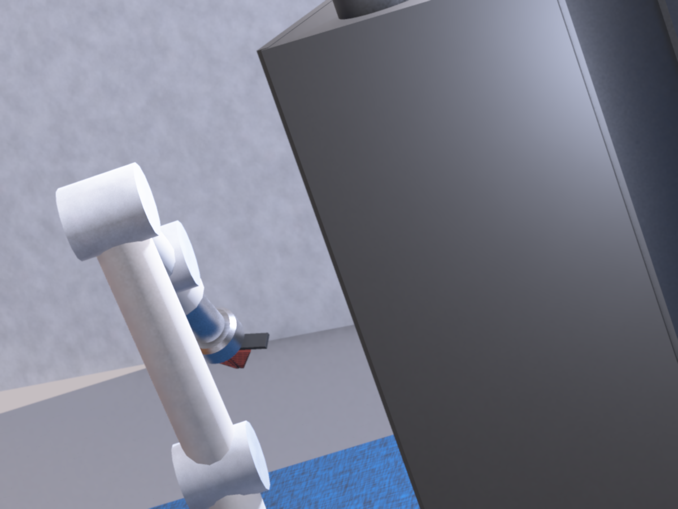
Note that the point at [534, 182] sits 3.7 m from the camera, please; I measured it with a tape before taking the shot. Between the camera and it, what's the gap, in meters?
3.7 m
